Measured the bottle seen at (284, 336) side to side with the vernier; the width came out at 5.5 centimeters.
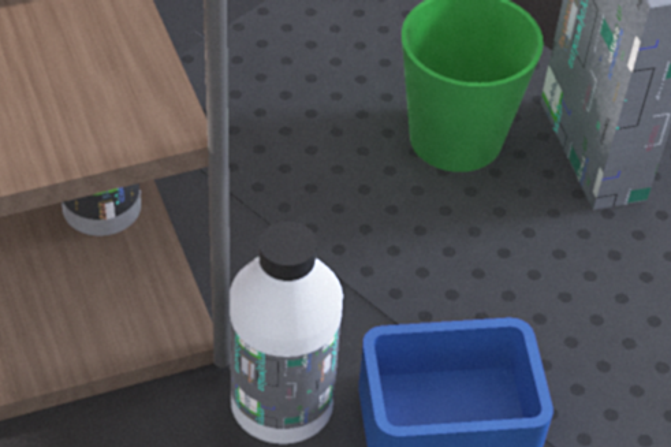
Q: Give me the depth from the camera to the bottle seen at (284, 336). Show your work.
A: Physical size = 5.5 cm (from the question)
Edge pixels: (230, 332), (339, 332)
Size in pixels = 339 - 230 = 109 px
Focal length ~ 1470 px
Distance from the camera = focal length * physical size / size in pixels = 1470 * 5.5 / 109 = 74.2 cm
